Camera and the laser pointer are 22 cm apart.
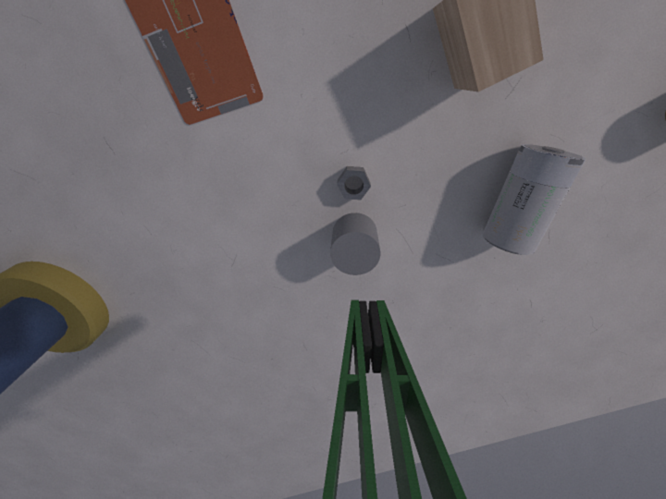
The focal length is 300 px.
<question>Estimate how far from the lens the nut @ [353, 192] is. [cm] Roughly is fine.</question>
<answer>roughly 20 cm</answer>
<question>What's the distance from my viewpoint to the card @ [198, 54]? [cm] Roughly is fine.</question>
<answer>roughly 17 cm</answer>
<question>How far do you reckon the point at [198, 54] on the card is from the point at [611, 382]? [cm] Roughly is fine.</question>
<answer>roughly 44 cm</answer>
